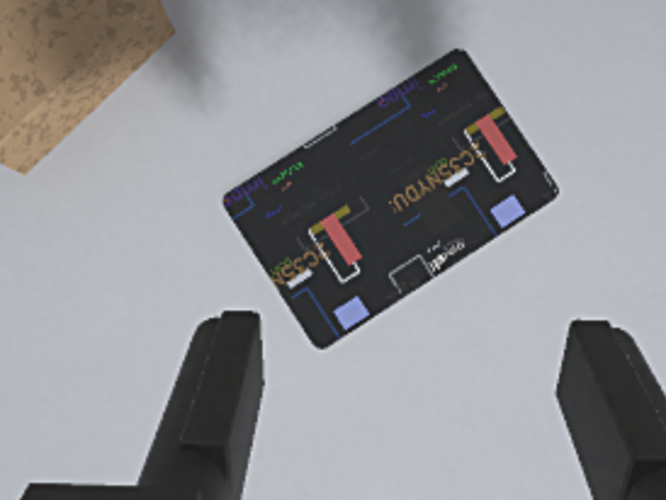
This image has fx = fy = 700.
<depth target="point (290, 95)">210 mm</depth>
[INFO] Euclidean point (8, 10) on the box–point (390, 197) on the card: 115 mm
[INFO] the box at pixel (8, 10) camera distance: 188 mm
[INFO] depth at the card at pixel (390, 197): 206 mm
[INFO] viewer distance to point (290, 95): 210 mm
